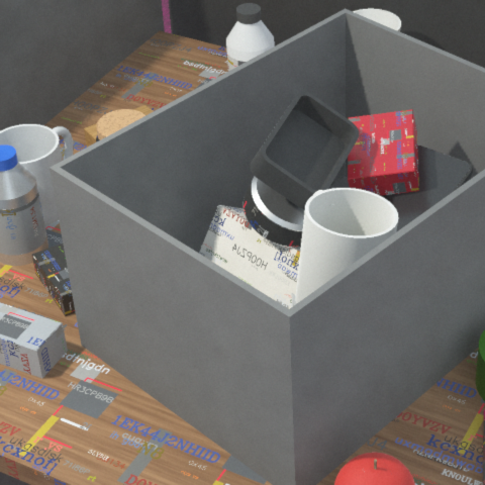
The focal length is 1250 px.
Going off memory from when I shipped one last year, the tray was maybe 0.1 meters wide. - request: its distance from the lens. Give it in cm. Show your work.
True size ~ 7.4 cm
Opposite edges: (273, 128), (337, 172)
Size in pixels = sqrt((337 - 273)**2 + (172 - 128)**2) = 78 px
Distance from the camera = focal length * true size / size in pixels = 1250 * 7.4 / 78 = 118.6 cm
